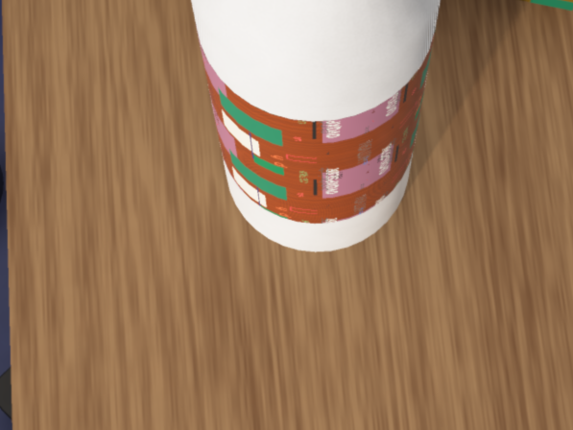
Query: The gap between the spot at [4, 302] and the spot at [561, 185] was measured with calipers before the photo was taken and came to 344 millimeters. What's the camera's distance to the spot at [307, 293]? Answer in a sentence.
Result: The range from the camera to the spot at [307, 293] is 712 millimeters.
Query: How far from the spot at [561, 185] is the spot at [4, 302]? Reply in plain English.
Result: Straight-line distance, the spot at [4, 302] to the spot at [561, 185]: 344 millimeters.
